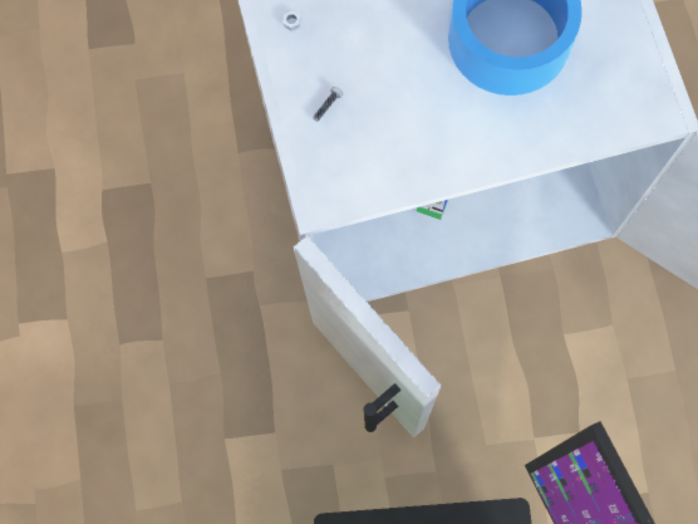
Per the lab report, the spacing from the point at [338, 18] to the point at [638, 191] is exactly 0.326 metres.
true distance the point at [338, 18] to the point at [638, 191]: 0.326 metres
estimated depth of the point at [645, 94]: 0.874 metres
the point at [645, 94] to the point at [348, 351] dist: 0.354 metres
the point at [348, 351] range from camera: 1.04 metres
